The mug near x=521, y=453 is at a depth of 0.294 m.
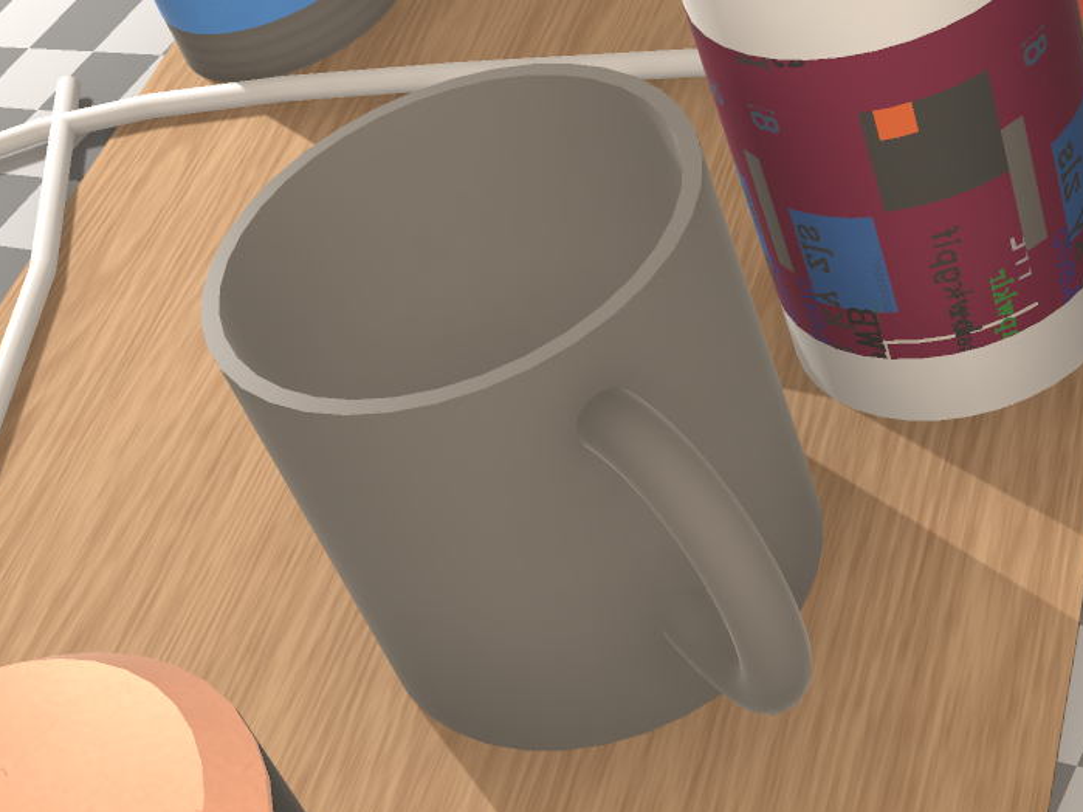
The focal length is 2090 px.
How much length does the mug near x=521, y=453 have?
It's 0.111 m long.

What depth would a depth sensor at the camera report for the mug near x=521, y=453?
It's 0.294 m, as stated.

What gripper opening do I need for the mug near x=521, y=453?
0.076 m

